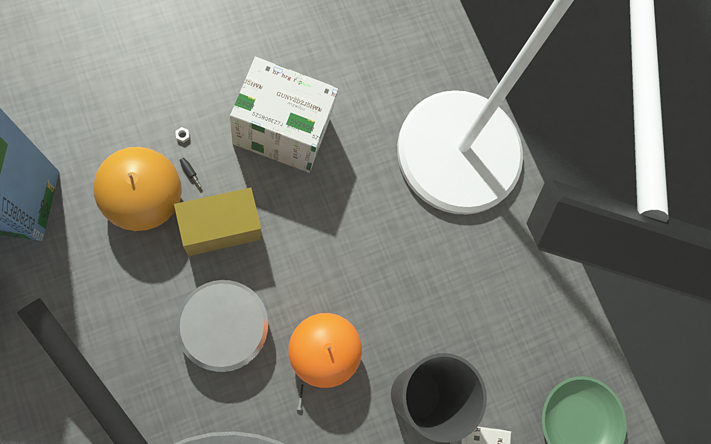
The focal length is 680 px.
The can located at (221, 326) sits 64 centimeters from the camera.
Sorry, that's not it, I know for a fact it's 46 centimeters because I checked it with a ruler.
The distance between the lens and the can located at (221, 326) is 46 centimeters.
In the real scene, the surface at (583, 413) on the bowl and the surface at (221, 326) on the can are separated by 27 centimeters, point to point.
